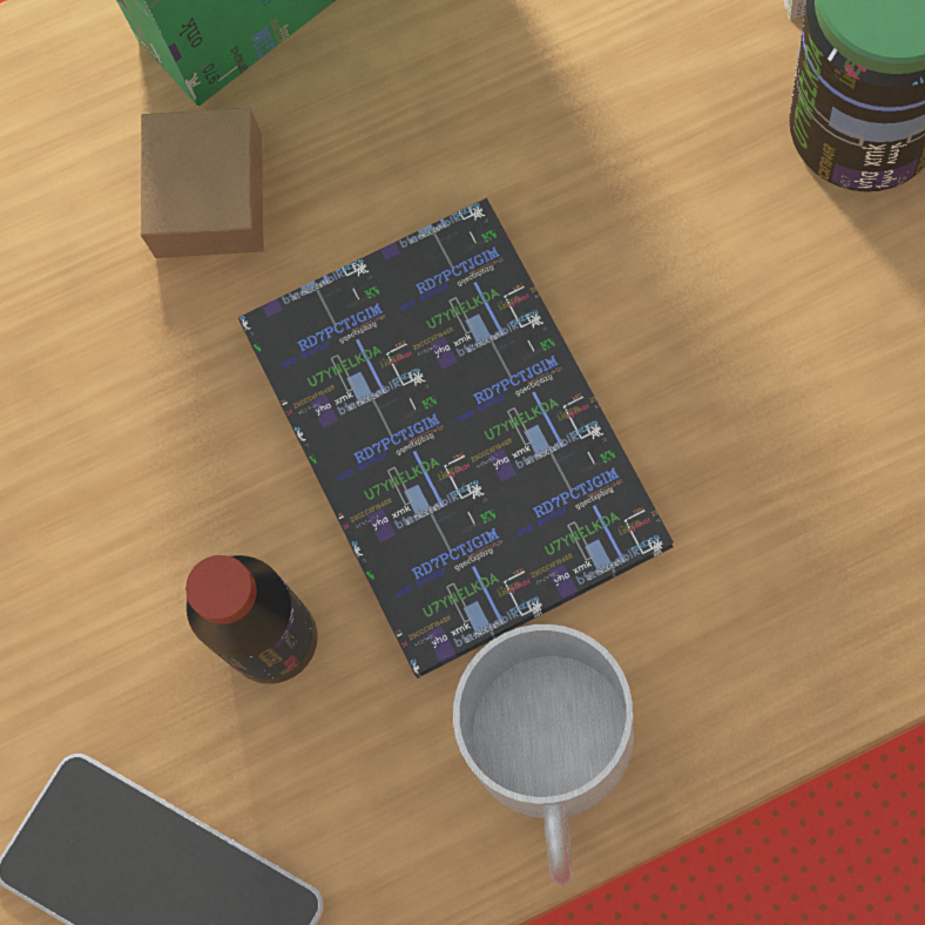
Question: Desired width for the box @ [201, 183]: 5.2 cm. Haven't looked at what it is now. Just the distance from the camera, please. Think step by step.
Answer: True size ≈ 6.5 cm
Endpoints: (141, 183), (262, 183)
Apparent size = 262 - 141 = 121 px
Focal length ≈ 1940 px
Distance = focal length × true size / apparent size = 1940 × 6.5 / 121 = 104.2 cm
